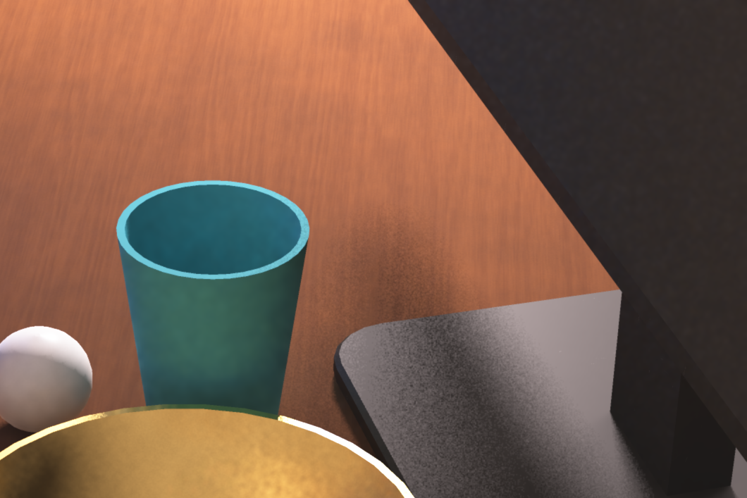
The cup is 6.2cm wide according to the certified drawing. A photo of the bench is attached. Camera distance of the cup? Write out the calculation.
True span ≈ 6.2 cm, as given
Endpoints: (126, 288), (297, 301)
Span in the image = √((297 − 126)² + (301 − 288)²) = 171 px
Focal length ≈ 2620 px
Depth = focal length × true span / span in the image = 2620 × 6.2 / 171 = 95.0 cm
